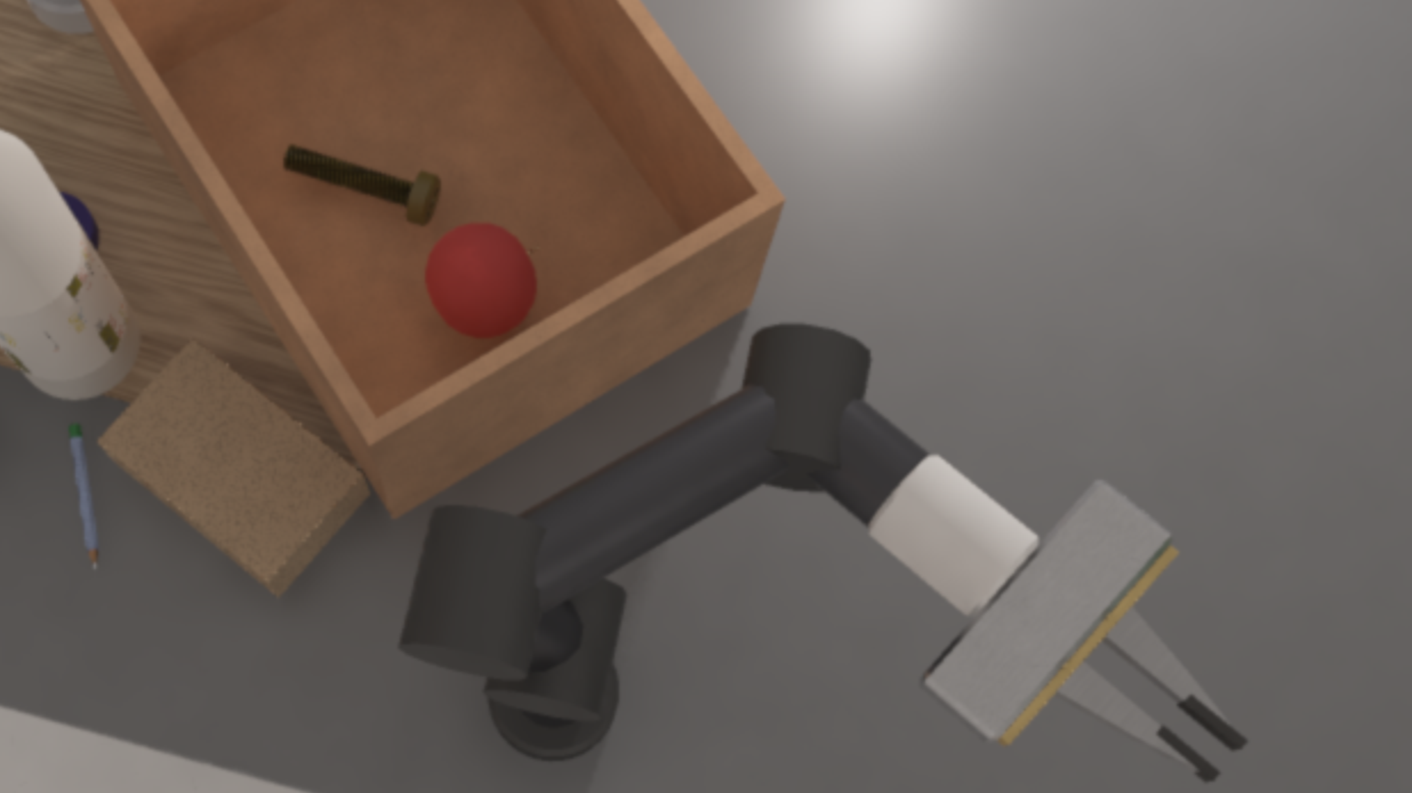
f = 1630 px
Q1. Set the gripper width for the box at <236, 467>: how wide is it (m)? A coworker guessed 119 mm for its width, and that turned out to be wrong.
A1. around 0.098 metres

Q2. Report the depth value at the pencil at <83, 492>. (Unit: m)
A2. around 1.13 metres

